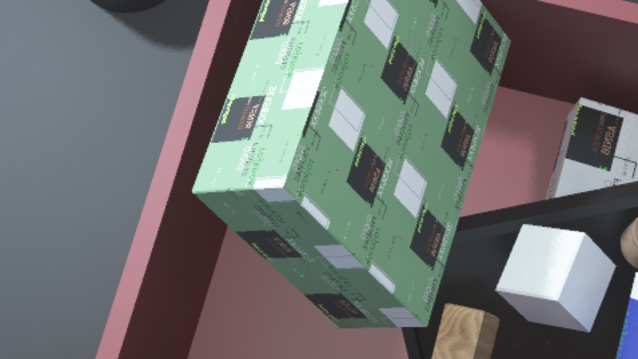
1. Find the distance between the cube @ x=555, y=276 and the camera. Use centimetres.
106.8 centimeters
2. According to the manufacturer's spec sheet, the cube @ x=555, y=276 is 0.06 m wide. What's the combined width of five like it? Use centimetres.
30 centimeters
